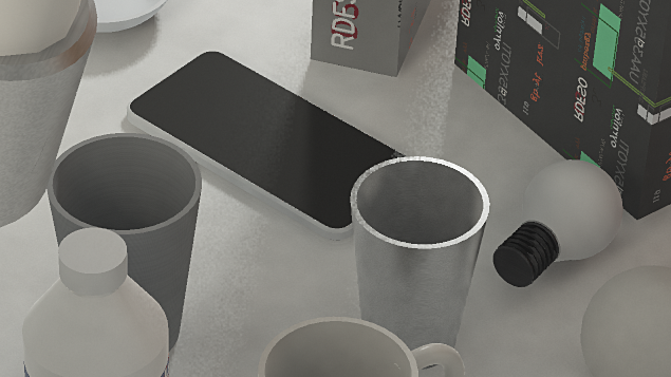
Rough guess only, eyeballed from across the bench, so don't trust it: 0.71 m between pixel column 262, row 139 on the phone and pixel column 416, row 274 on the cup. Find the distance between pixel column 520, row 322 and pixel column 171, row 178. 0.2 m
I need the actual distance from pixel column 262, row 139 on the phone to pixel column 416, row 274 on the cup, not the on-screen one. 0.2 m
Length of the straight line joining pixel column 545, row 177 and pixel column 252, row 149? 0.17 m
